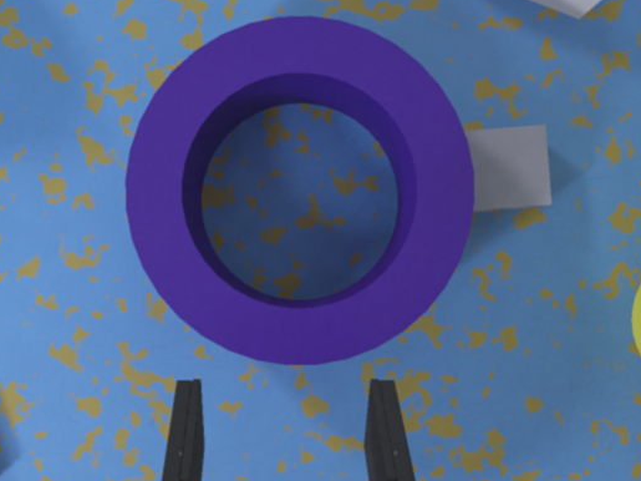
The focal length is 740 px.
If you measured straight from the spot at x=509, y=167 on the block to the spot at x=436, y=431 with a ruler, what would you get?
approximately 10.3 centimetres

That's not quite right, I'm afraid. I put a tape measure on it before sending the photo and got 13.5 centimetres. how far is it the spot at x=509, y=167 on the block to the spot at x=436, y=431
13.5 centimetres

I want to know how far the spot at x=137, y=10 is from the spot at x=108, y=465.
approximately 23.1 centimetres

